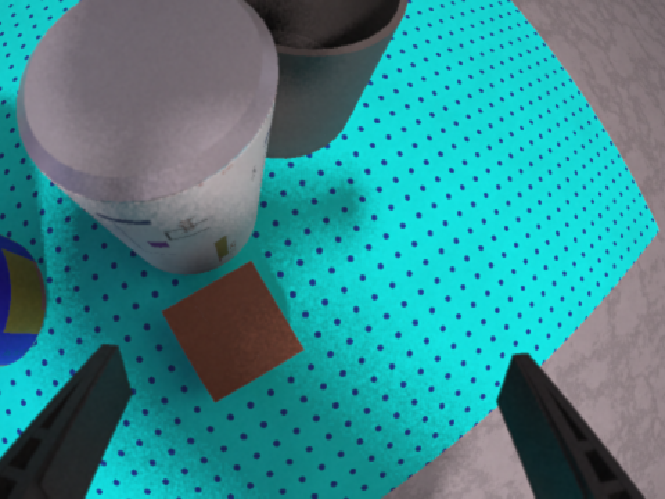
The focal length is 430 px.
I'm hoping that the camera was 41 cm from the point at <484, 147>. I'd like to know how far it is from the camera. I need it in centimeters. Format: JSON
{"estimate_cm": 25}
